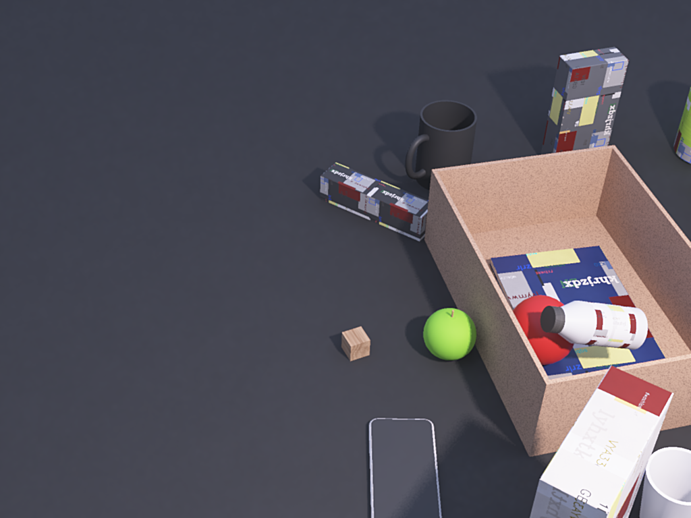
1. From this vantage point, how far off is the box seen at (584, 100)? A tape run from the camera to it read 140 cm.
140 cm
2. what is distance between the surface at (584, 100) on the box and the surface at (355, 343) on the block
roughly 50.7 cm
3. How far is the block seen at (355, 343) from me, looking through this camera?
roughly 116.8 cm
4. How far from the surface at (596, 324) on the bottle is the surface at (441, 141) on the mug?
roughly 39.7 cm
